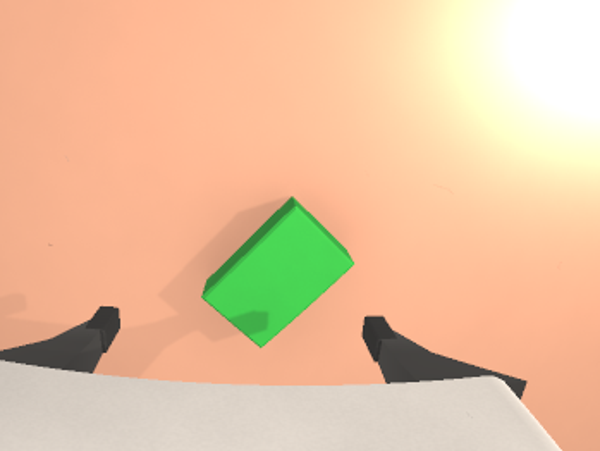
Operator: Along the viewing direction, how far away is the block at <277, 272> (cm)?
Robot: 18.1
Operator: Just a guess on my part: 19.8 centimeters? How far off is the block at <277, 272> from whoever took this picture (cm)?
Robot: 18.1
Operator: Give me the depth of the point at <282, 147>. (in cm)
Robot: 18.9
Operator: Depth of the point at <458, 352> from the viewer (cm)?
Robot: 22.5
